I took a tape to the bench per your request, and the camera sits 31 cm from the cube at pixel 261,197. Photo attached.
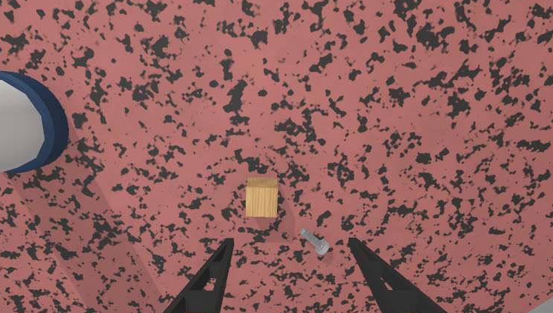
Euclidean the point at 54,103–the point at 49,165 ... 8.7 cm
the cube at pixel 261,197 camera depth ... 31 cm
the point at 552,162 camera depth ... 35.8 cm
